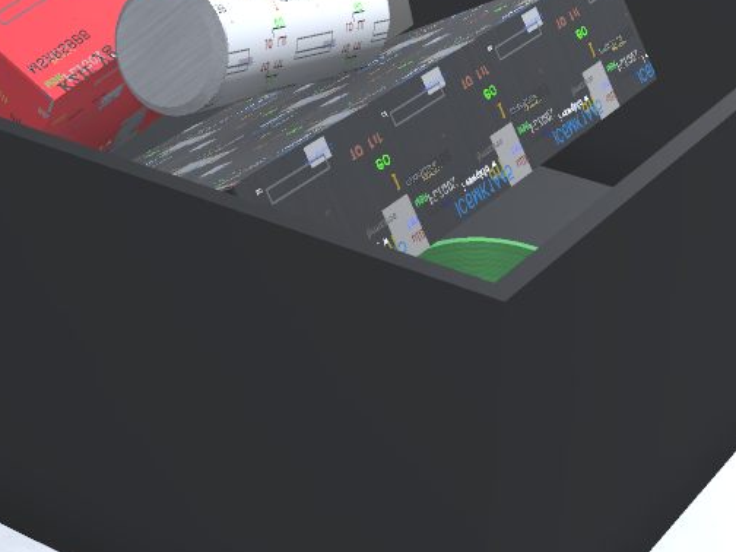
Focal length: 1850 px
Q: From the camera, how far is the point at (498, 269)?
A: 72.3 cm
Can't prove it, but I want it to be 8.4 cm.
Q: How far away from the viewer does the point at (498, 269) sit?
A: 72.3 cm
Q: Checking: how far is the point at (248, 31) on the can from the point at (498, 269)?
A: 13.4 cm
